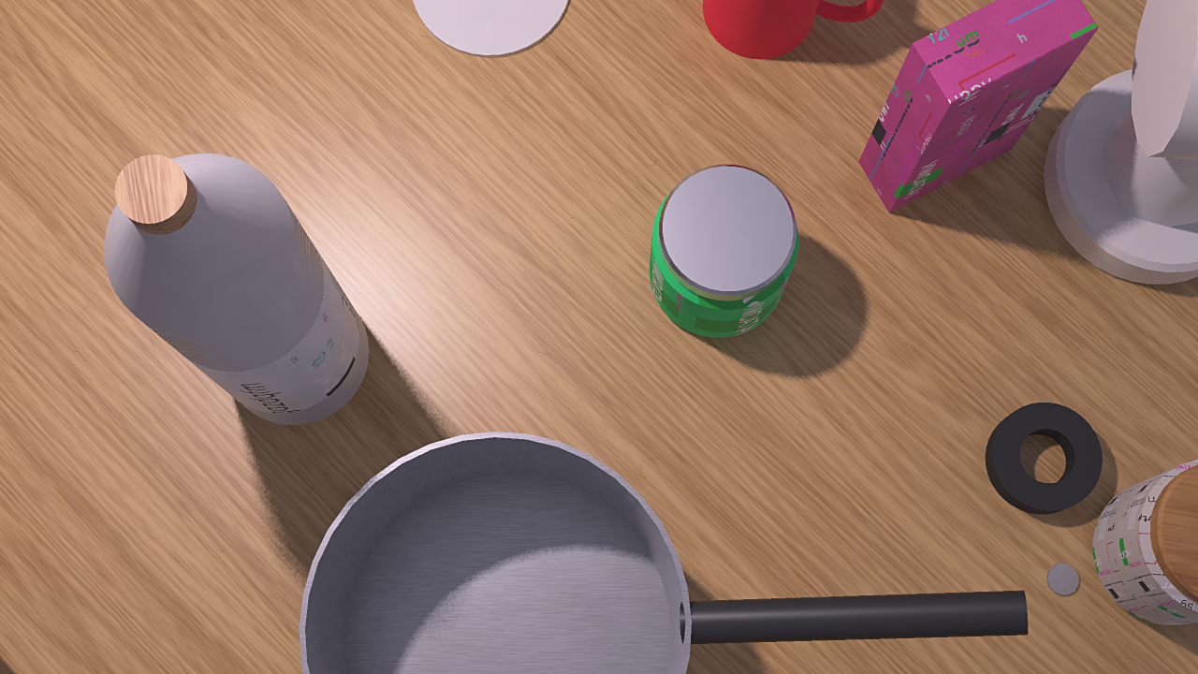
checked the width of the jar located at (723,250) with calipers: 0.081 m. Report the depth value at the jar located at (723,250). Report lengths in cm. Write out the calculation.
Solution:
Real span = 8.1 cm (your figure)
Opposite edges: (653, 227), (790, 273)
Span in the image = sqrt((790 - 653)^2 + (273 - 227)^2) = 145 px
Focal length ≈ 1580 px
Depth = focal length * real span / span in the image = 1580 * 8.1 / 145 = 88.3 cm
